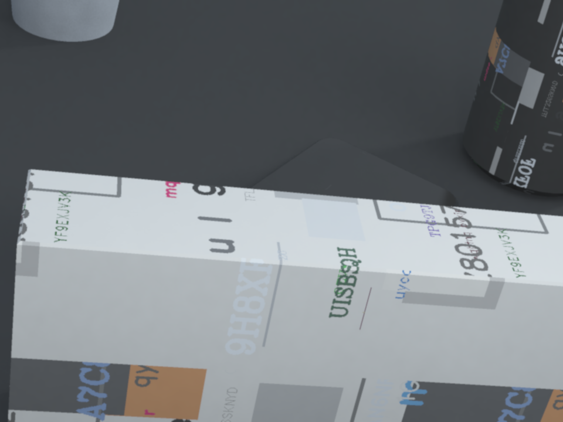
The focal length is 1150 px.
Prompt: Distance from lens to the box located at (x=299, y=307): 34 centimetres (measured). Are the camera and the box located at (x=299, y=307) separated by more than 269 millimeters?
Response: Yes

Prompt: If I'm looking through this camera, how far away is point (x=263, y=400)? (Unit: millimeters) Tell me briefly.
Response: The depth is 360 millimeters.

